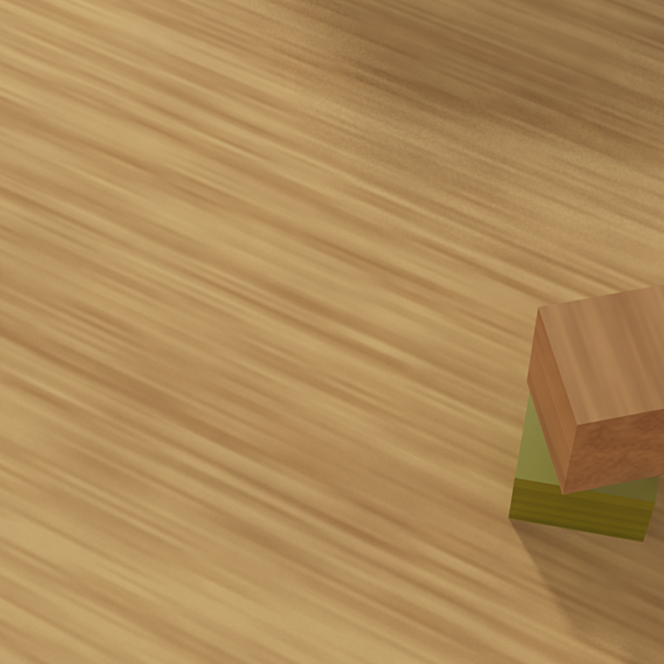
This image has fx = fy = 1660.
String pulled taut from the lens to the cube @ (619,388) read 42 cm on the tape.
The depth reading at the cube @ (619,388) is 42 cm.
